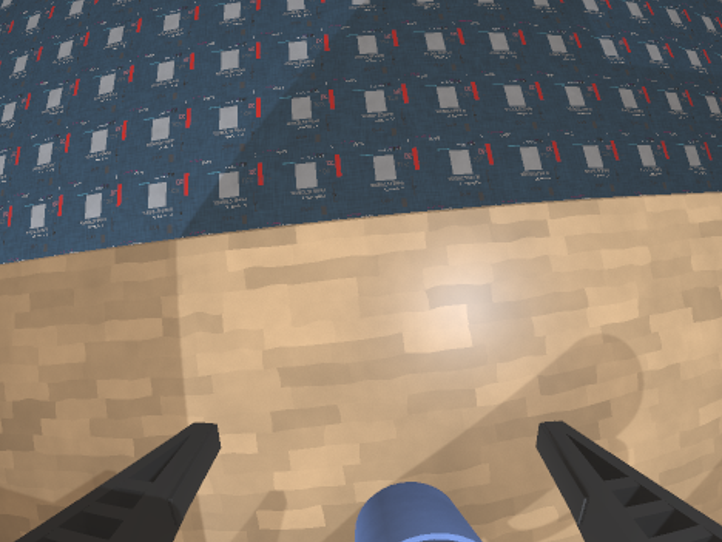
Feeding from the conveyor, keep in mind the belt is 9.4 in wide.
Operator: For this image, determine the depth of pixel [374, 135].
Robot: About 52 in.
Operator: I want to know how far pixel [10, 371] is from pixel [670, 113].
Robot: About 73.2 in.
